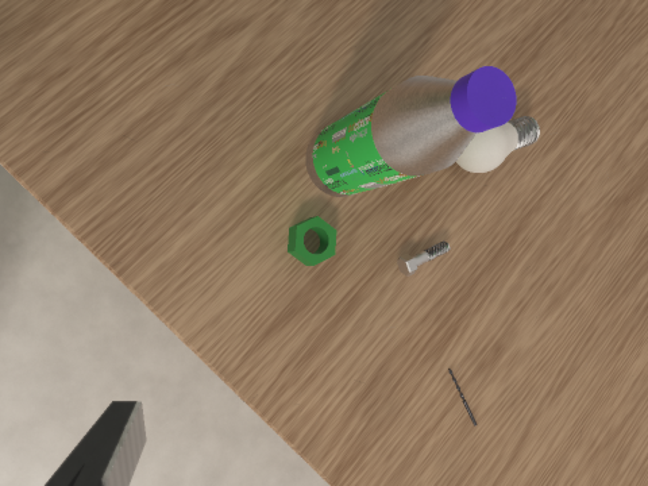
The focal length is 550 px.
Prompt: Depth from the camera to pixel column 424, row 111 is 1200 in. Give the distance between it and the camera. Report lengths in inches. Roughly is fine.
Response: That 1200 in doesn't fit this picture. I'd estimate 12 in.

